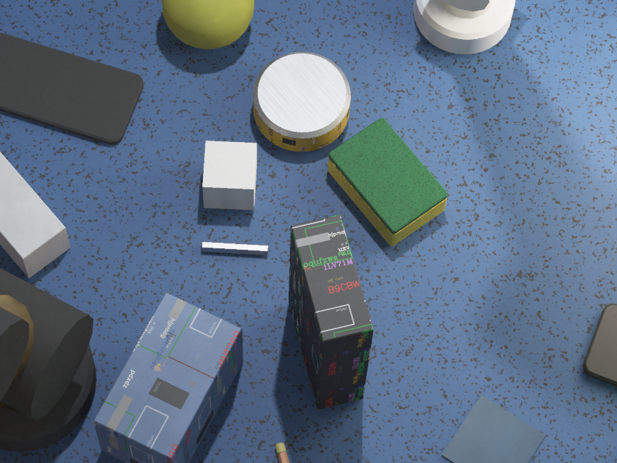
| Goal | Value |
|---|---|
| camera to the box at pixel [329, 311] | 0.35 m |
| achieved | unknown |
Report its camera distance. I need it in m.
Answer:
1.41
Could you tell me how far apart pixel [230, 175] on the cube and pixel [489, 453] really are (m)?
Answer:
0.32
